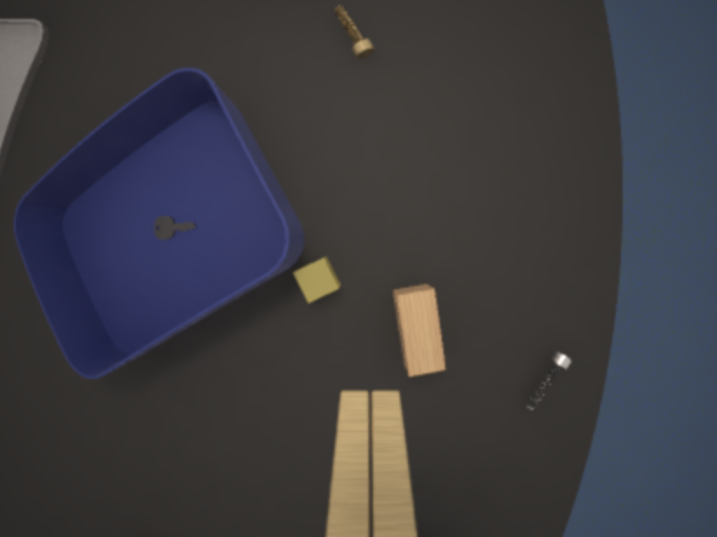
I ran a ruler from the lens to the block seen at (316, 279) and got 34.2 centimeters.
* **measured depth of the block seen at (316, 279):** 34.2 centimeters
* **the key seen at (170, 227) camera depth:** 36.1 centimeters
